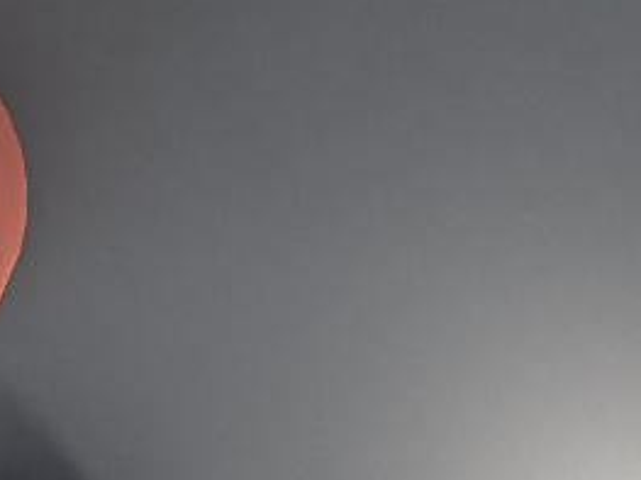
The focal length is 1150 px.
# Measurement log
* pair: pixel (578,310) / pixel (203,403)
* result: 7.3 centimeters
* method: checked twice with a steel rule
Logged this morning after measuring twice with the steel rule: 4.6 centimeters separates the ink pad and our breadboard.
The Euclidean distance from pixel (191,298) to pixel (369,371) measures 3.7 centimeters.
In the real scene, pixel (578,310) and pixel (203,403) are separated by 7.3 centimeters, point to point.
